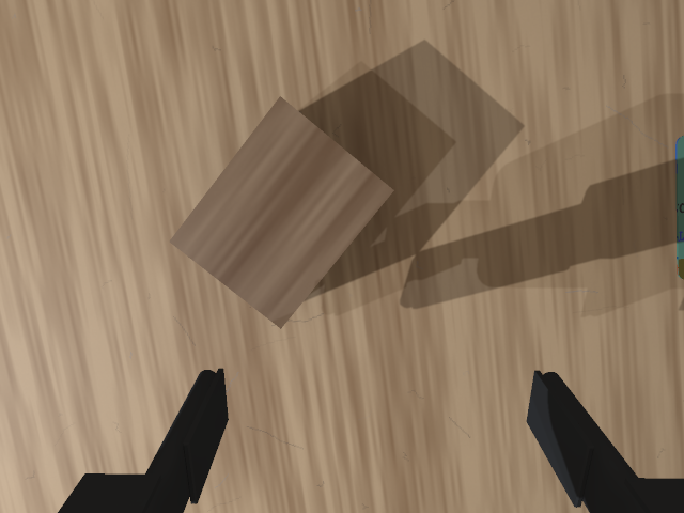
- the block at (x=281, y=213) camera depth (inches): 6
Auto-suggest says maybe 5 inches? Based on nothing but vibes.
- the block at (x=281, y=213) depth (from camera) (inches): 6
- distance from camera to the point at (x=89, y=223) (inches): 7
